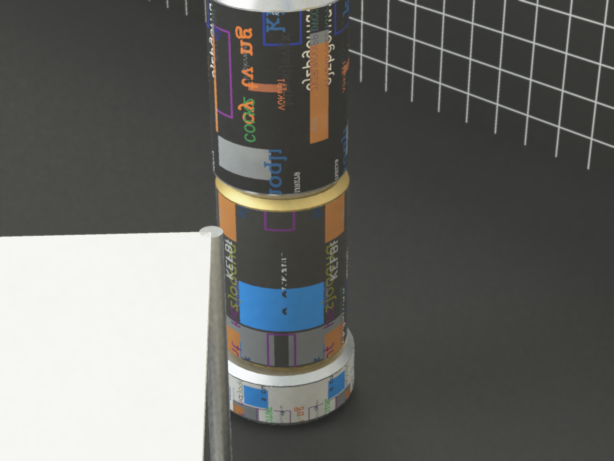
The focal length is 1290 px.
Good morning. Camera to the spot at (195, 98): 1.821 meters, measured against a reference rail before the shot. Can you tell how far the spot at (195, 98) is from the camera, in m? 1.821
